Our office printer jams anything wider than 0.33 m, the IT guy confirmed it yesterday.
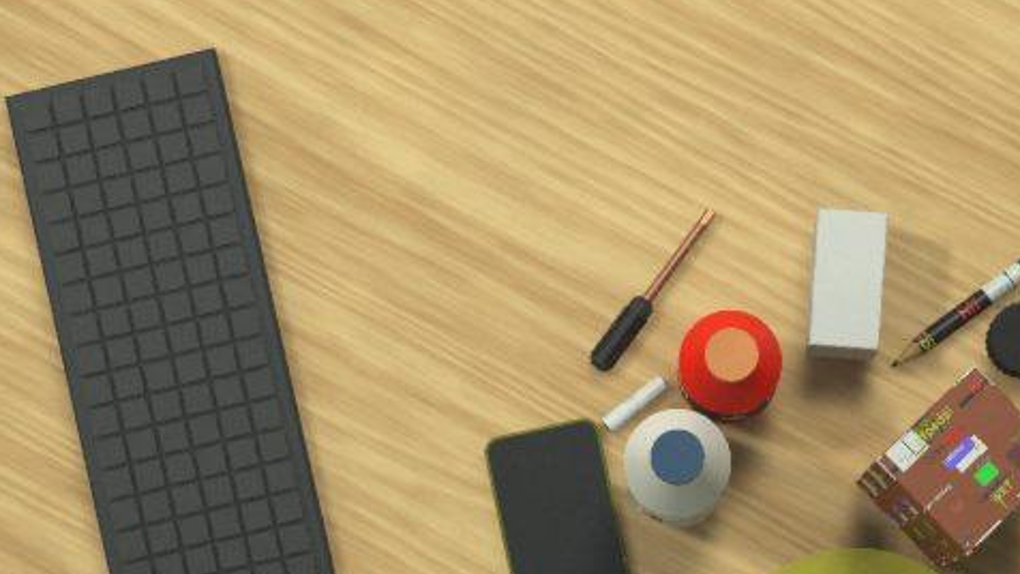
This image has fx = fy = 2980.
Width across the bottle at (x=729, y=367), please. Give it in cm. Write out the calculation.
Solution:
Distance from the camera ≈ 170.4 cm
Endpoints: (680, 368), (781, 368)
Apparent size = 781 - 680 = 101 px
True size = distance from the camera * apparent size / focal length = 170.4 * 101 / 2980 = 5.8 cm
